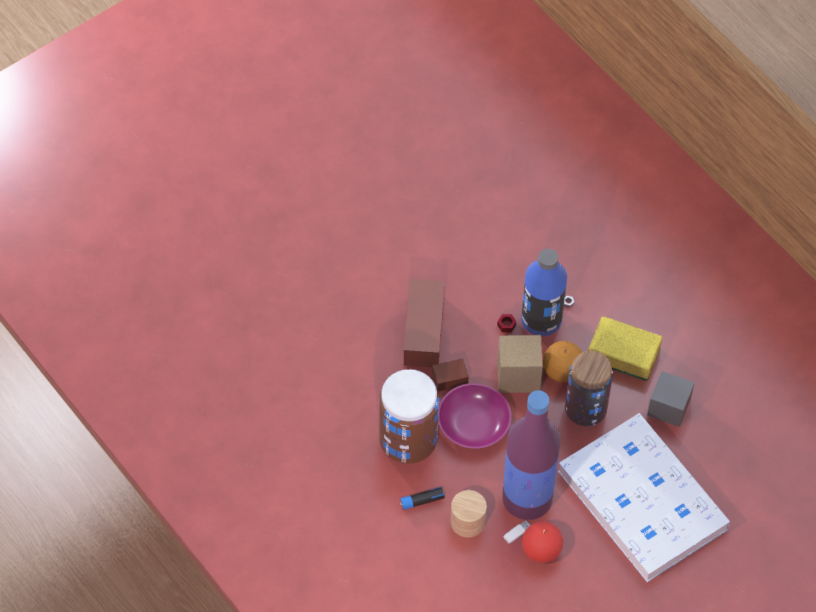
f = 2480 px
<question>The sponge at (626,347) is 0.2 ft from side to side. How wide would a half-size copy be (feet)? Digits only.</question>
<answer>0.1</answer>
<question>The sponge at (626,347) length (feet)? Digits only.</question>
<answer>0.3</answer>
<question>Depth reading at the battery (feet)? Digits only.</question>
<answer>10.4</answer>
